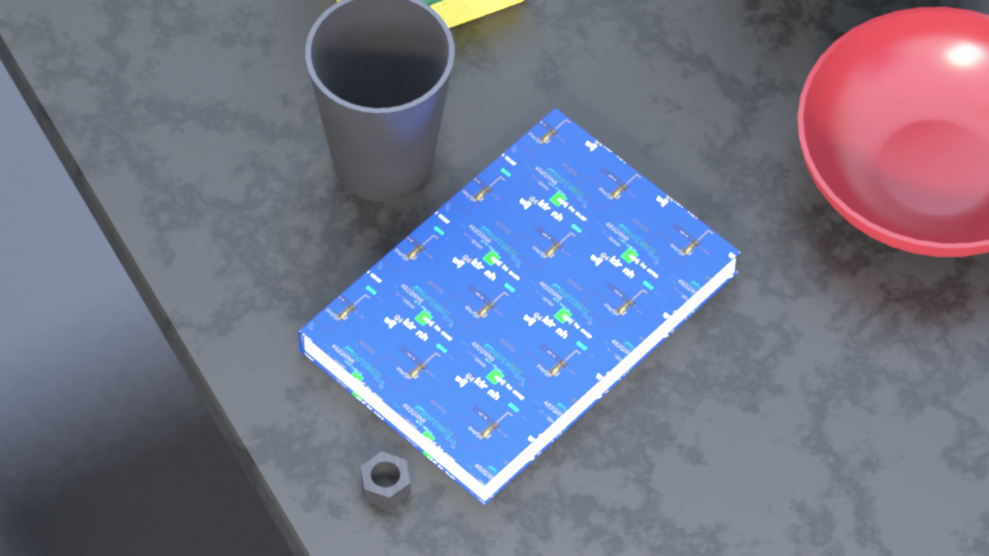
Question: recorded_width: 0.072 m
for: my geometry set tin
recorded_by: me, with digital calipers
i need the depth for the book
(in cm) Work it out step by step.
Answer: Real span ≈ 14.7 cm
Edge pixels: (437, 211), (605, 394)
Span in pixels = √((605 - 437)² + (394 - 211)²) = 248 px
Focal length ≈ 3780 px
Distance = focal length × real span / span in pixels = 3780 × 14.7 / 248 = 224.1 cm
